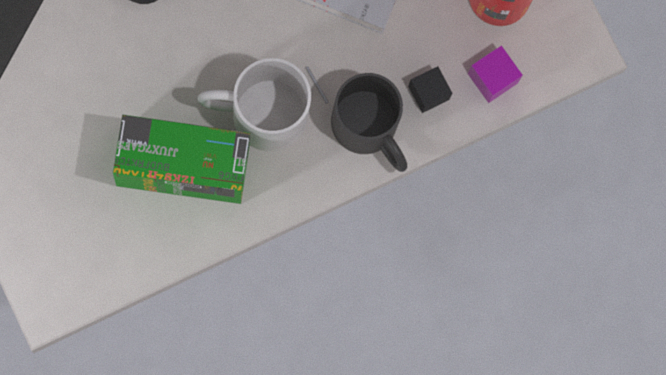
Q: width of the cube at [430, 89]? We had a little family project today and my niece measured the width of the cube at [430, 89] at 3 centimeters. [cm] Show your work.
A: True span = 3.0 cm (as stated)
So the width is 3.0 cm.
